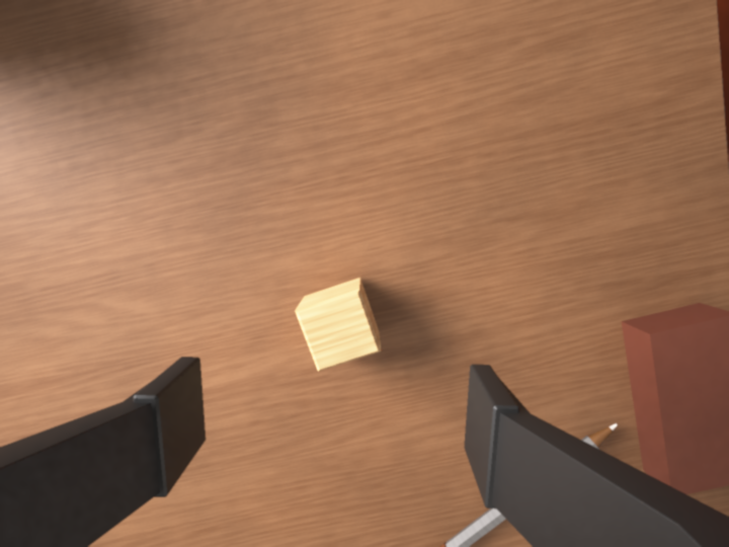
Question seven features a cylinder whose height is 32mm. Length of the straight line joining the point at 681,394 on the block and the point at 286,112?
Around 226mm, point to point.

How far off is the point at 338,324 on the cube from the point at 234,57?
Just about 129mm.

